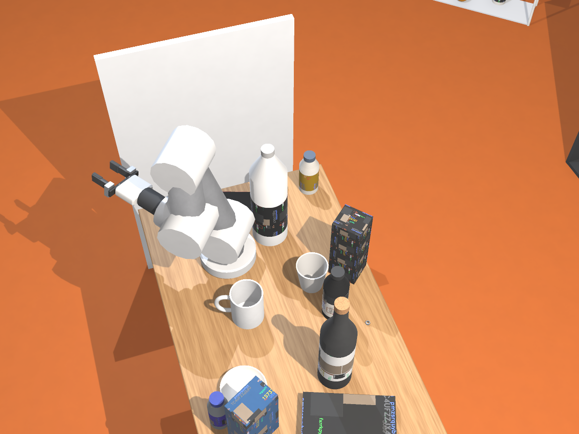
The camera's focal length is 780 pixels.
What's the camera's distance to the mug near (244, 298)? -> 1.8 m
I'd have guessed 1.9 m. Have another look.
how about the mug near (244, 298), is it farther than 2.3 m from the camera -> nope
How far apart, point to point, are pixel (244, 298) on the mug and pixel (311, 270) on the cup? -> 0.2 m
